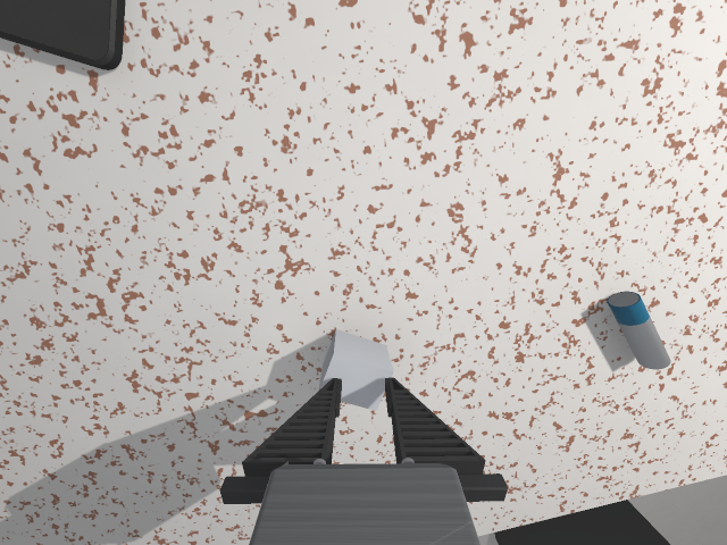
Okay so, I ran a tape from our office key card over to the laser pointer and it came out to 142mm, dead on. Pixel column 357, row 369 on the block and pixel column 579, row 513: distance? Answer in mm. roughly 1842mm
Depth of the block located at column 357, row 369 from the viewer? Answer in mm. roughly 163mm
